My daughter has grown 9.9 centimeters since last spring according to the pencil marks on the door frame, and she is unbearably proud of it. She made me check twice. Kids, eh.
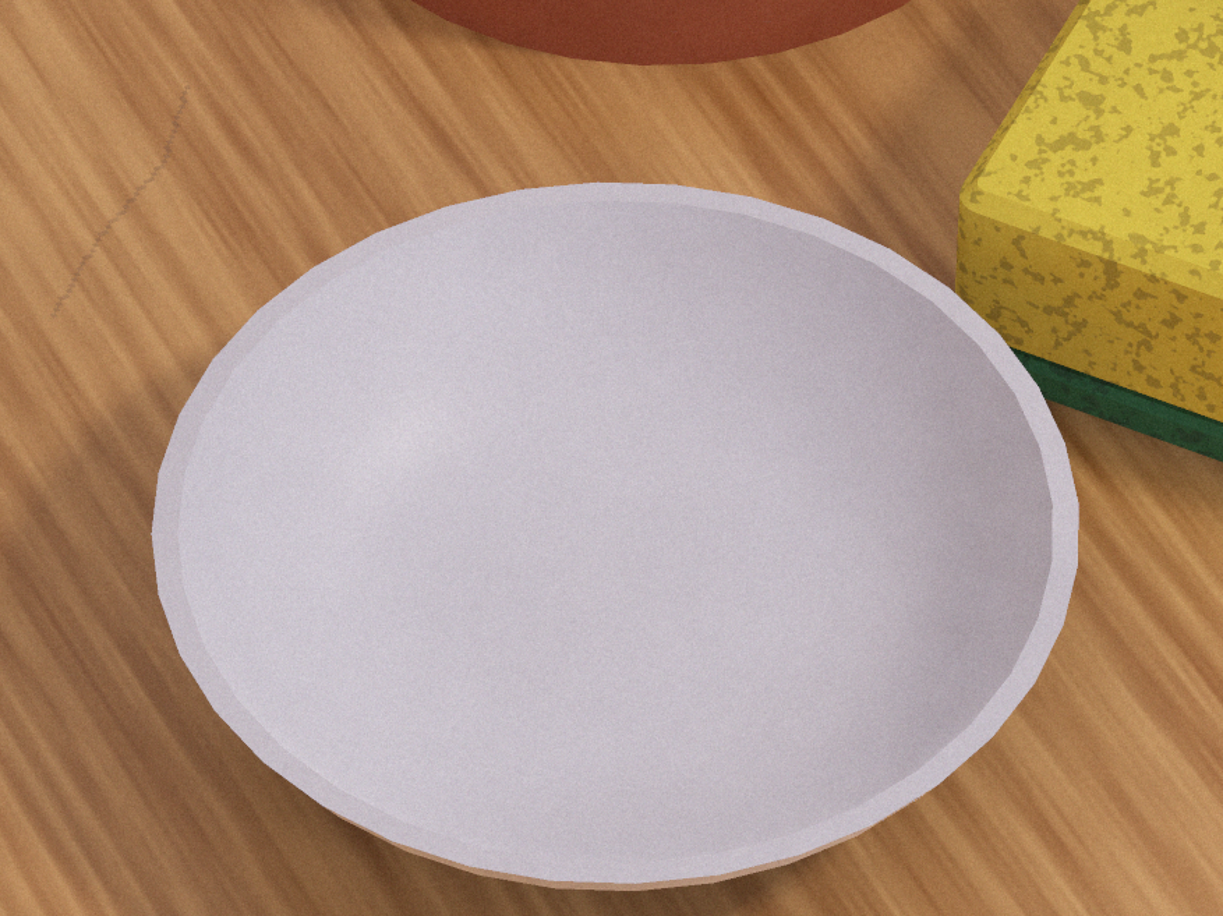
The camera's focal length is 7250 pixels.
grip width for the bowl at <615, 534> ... 10.6 centimeters
